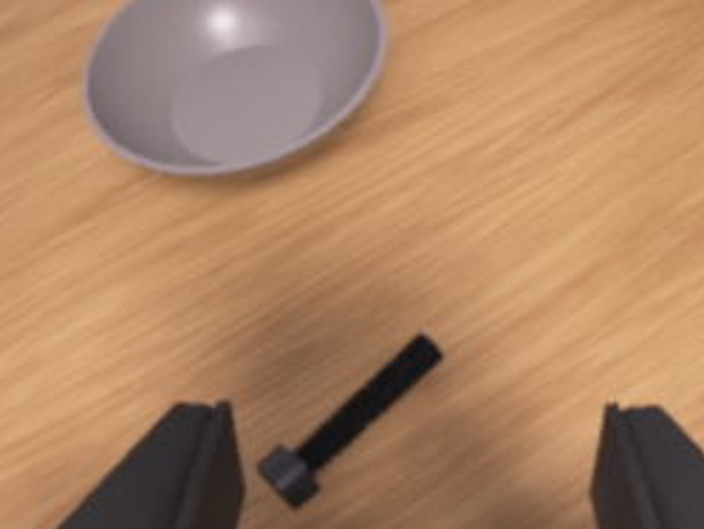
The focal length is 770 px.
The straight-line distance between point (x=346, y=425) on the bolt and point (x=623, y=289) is 105mm.
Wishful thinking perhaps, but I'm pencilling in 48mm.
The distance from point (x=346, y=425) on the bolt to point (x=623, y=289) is 105mm.
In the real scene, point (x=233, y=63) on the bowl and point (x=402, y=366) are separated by 159mm, point to point.
